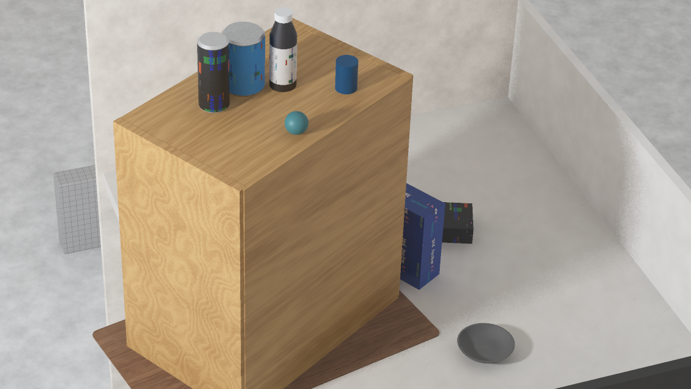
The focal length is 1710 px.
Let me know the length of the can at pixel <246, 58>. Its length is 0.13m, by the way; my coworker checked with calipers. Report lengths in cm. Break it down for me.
Physical size: about 13.0 cm (given)
So the length is 13.0 cm.
